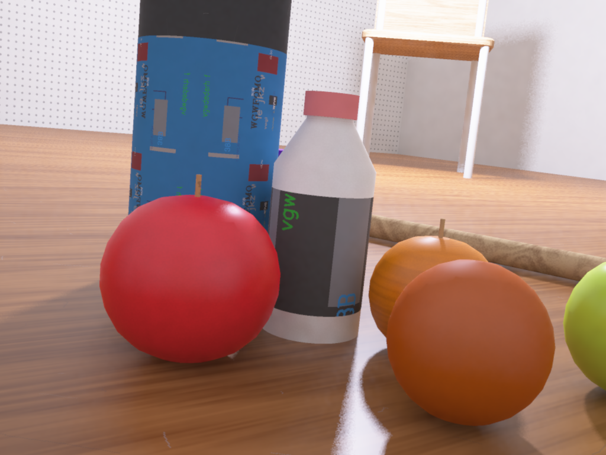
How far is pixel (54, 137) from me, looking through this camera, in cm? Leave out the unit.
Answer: 225
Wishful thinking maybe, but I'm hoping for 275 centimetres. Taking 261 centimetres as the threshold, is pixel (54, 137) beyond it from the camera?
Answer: no
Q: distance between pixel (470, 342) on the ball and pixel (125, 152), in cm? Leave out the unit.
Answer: 167
